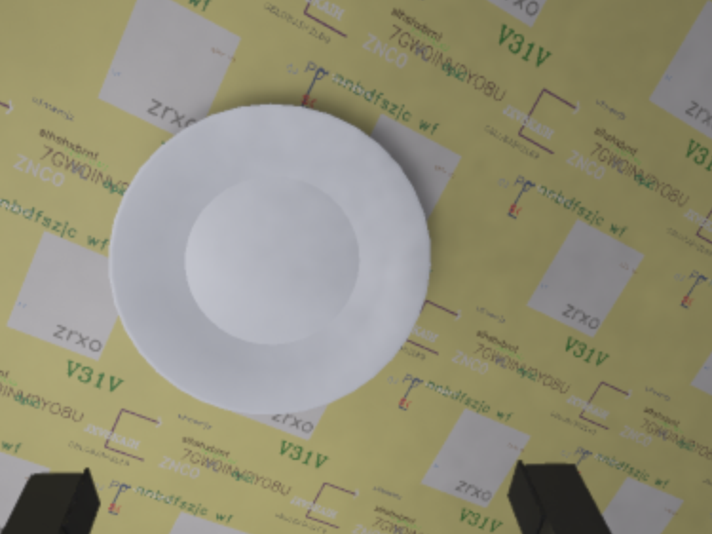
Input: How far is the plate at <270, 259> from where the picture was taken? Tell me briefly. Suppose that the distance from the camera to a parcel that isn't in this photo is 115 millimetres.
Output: It's 352 millimetres away.
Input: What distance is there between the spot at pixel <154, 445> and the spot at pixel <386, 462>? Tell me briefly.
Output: About 178 millimetres apart.
